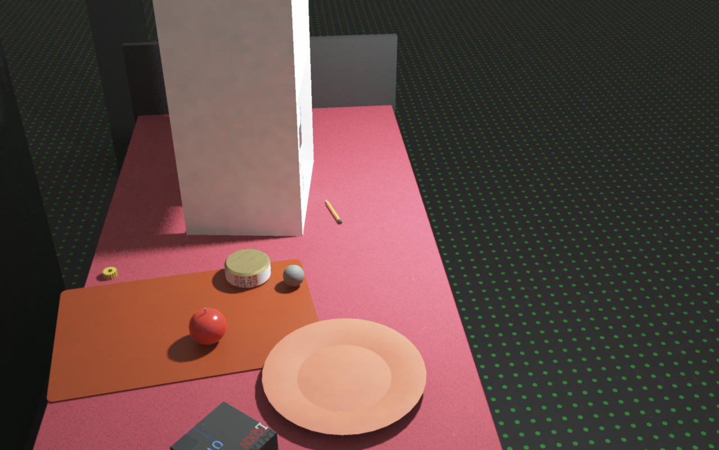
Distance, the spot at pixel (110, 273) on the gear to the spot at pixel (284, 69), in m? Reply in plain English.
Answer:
The straight-line distance between the spot at pixel (110, 273) on the gear and the spot at pixel (284, 69) is 0.5 m.
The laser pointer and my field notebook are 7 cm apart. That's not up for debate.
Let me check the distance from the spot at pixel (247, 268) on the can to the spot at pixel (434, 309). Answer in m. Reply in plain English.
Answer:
Between the spot at pixel (247, 268) on the can and the spot at pixel (434, 309), the distance is 0.35 m.
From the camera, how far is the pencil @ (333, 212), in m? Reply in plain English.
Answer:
The pencil @ (333, 212) has a depth from the camera of 1.65 m.
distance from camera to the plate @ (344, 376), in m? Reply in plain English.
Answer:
The plate @ (344, 376) is at a depth of 1.24 m.
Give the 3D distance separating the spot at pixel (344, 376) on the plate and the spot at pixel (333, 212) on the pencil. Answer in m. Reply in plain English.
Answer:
The straight-line distance between the spot at pixel (344, 376) on the plate and the spot at pixel (333, 212) on the pencil is 0.49 m.
